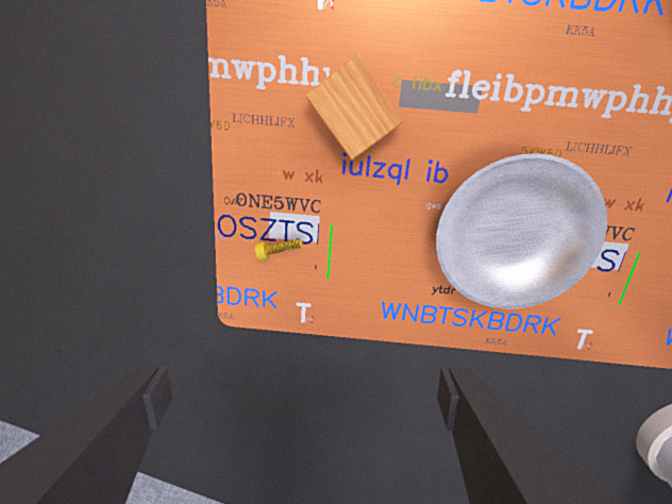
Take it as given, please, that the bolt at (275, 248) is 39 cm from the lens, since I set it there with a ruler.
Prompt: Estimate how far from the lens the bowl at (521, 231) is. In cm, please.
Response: 37.9

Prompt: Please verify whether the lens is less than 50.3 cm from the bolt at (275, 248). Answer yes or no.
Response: Yes.

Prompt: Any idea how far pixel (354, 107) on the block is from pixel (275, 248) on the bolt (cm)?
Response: 14.5

